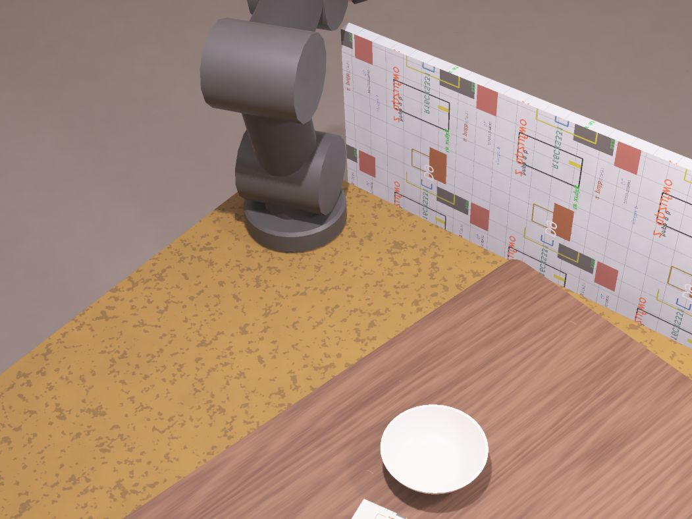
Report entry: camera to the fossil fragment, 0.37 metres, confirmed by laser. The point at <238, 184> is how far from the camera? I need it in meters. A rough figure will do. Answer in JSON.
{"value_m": 1.39}

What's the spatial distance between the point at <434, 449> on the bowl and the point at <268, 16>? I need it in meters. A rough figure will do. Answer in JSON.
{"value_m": 0.54}

